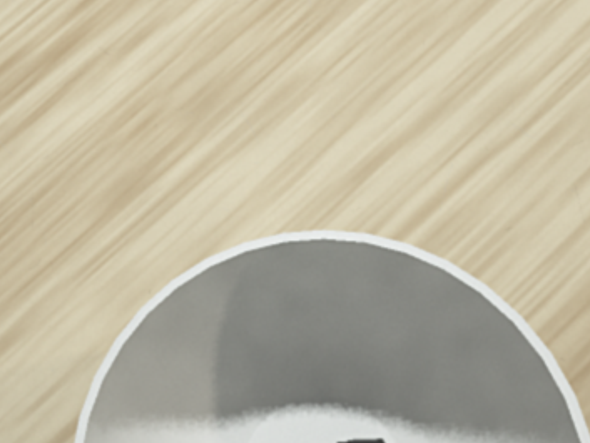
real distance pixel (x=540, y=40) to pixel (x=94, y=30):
22 cm
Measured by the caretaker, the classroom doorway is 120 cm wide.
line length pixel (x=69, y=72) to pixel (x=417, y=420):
24 cm
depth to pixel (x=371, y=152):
32 cm
